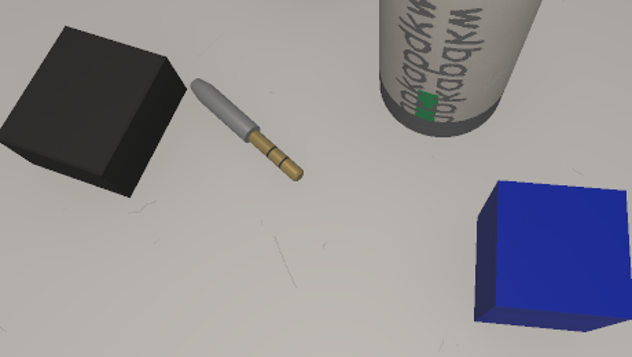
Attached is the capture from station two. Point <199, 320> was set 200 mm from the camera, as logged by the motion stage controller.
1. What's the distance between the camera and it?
200 mm from the camera.
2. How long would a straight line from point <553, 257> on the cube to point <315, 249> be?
85 mm
